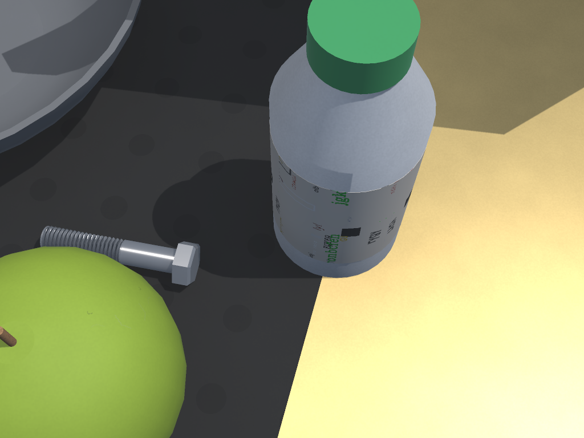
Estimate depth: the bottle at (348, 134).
Approx. 20.2 cm.

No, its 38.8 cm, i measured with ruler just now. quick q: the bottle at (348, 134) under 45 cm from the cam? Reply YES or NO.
YES.

